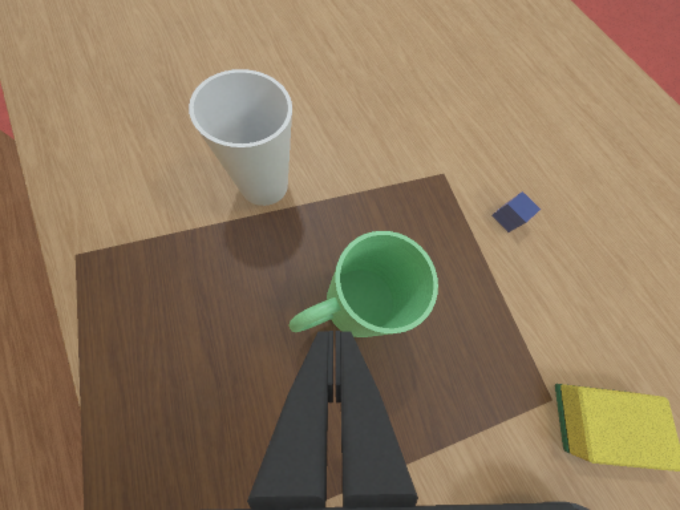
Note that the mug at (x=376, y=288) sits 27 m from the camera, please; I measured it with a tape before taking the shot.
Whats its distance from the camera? Roughly 27.2 cm. The 27 m figure must have the wrong number or unit.
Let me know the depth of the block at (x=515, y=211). Approximately 29.3 cm
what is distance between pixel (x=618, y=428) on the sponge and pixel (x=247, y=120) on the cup Approximately 42.6 cm
